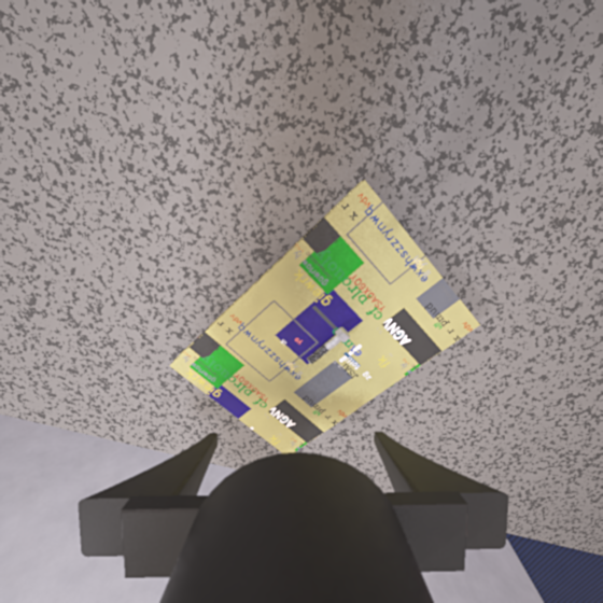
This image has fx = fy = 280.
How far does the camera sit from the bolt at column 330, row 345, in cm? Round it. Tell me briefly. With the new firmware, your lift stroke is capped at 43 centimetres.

The bolt at column 330, row 345 sits about 20 centimetres away.

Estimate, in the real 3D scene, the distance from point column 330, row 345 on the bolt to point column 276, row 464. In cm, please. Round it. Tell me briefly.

Looks like 13 centimetres.

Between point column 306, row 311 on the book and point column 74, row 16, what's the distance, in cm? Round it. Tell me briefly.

About 20 centimetres apart.

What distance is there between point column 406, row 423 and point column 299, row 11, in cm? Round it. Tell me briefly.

~29 centimetres

